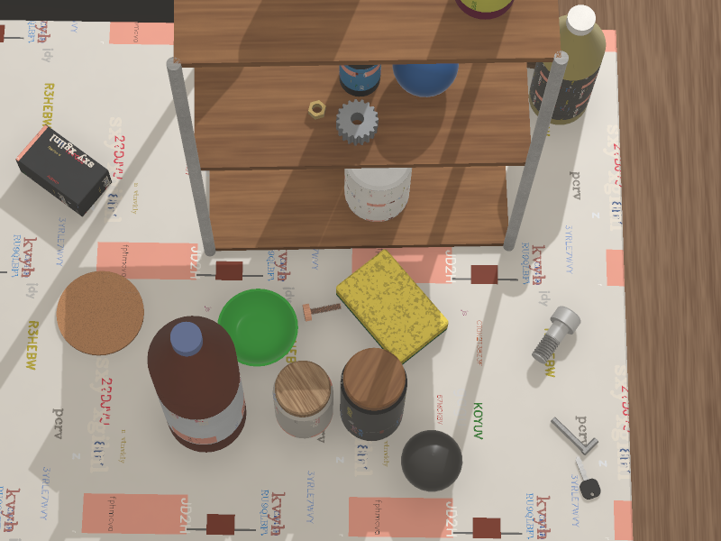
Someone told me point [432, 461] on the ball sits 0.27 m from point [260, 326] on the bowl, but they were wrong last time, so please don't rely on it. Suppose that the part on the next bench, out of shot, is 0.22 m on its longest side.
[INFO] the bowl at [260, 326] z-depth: 2.12 m.
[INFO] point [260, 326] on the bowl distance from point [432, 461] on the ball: 0.26 m.
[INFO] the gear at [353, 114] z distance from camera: 1.9 m.
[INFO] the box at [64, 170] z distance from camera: 2.13 m.
